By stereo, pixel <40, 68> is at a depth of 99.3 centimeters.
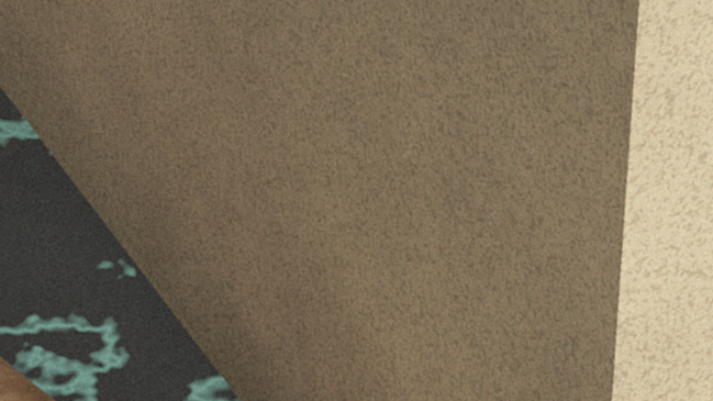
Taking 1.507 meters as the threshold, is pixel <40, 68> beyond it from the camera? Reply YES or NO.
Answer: NO.
